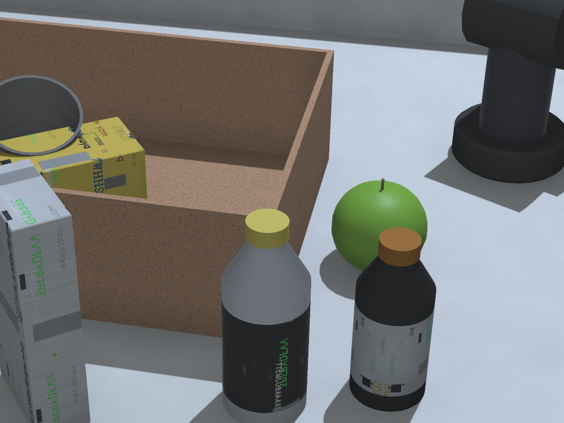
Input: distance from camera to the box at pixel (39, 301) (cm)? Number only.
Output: 78.4
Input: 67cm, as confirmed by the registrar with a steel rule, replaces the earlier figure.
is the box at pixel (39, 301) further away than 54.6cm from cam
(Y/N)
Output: Y
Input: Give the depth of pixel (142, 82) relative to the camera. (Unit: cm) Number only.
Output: 100.4
